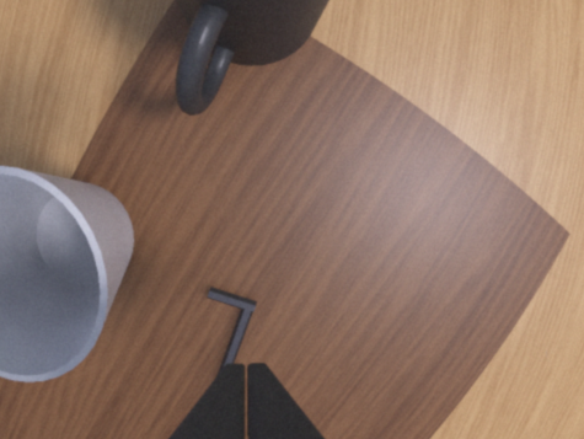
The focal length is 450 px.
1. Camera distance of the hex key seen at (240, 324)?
25 cm
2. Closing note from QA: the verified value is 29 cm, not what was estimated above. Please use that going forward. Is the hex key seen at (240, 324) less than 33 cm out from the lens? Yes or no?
yes
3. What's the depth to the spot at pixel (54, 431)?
29.8 cm
